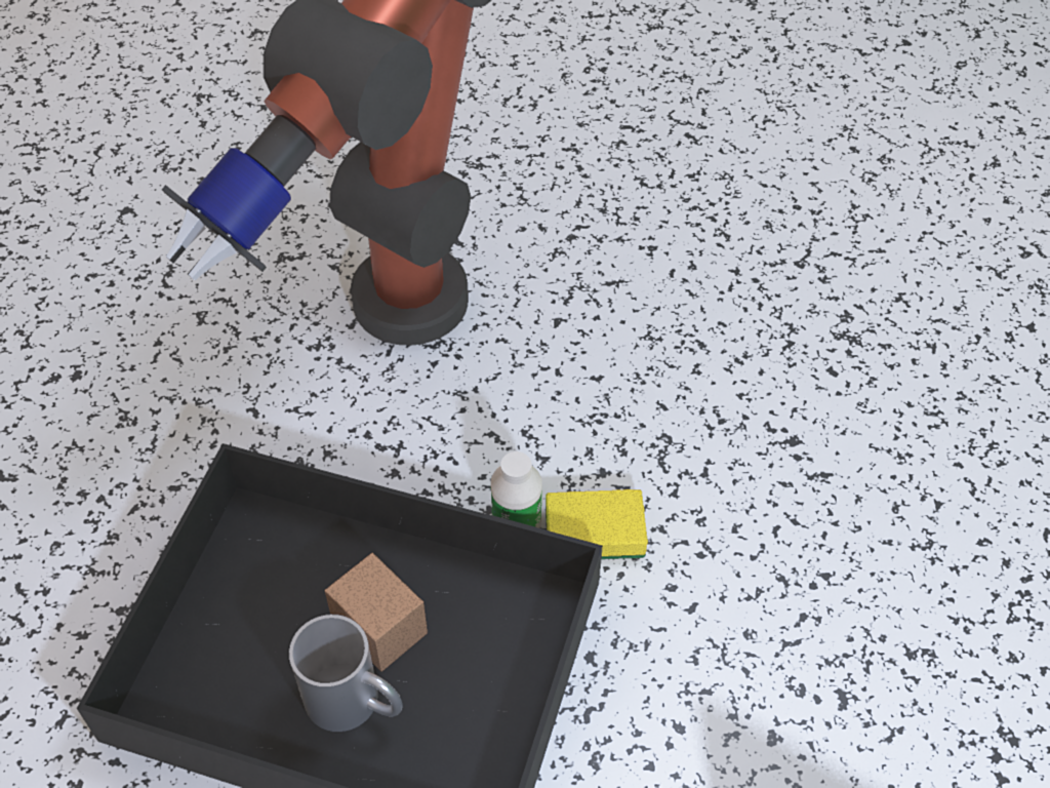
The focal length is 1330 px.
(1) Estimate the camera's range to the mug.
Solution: 1.27 metres
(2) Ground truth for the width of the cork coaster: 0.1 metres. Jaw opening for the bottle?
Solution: 0.05 metres
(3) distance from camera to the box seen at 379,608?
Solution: 1.24 metres
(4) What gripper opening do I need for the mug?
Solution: 0.07 metres
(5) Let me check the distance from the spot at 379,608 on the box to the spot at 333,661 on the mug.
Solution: 0.08 metres
